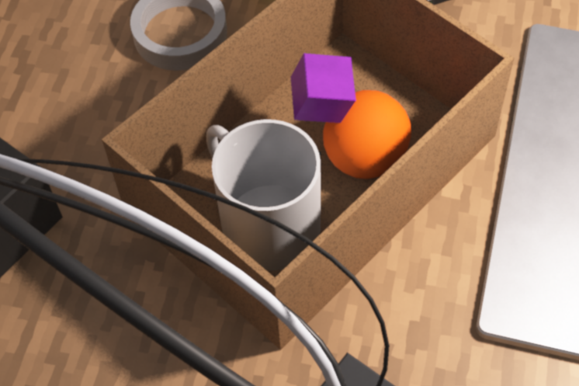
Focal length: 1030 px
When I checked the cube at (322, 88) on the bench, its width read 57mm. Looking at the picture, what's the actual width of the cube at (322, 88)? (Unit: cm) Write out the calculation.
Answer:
True span ≈ 5.7 cm (your figure)
Answer: 5.7 cm
